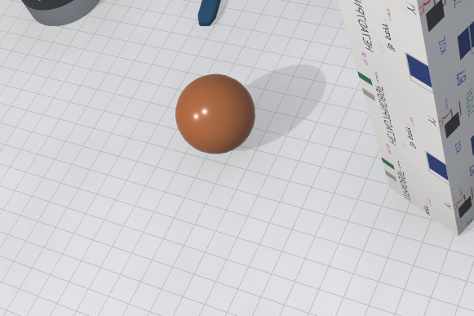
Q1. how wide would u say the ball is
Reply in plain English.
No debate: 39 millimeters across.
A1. The width of the ball is 39 millimeters.

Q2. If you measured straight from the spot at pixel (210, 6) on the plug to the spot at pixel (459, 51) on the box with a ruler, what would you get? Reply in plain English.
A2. The straight-line distance between the spot at pixel (210, 6) on the plug and the spot at pixel (459, 51) on the box is 230 millimeters.

